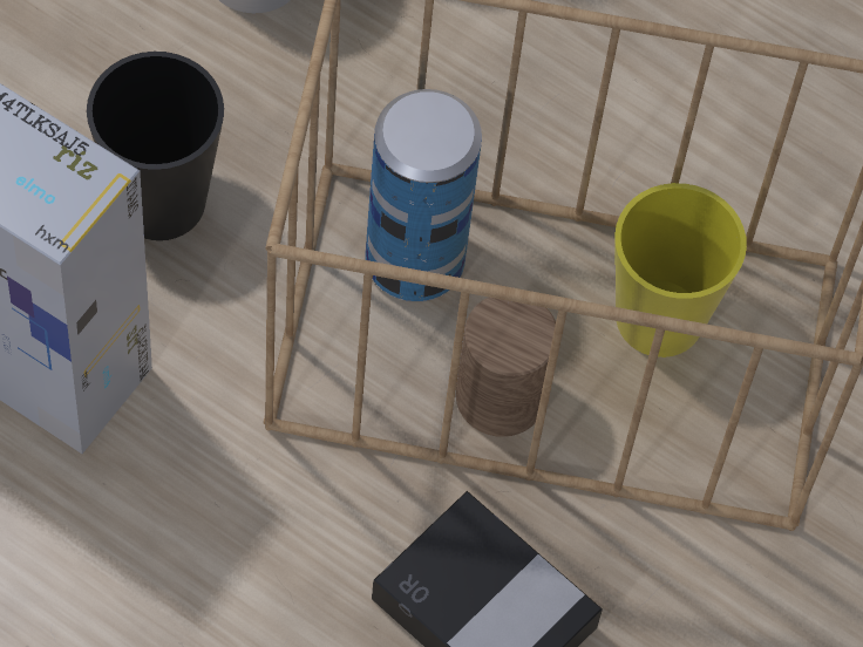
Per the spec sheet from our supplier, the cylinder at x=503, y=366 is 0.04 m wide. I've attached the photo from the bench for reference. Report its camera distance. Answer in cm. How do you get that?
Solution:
Physical size = 4.0 cm (as stated)
Edges: (461, 360), (544, 376)
Apparent size = √((544 − 461)² + (376 − 360)²) = 85 px
Focal length ≈ 3020 px
Depth = focal length × physical size / apparent size = 3020 × 4.0 / 85 = 142.1 cm
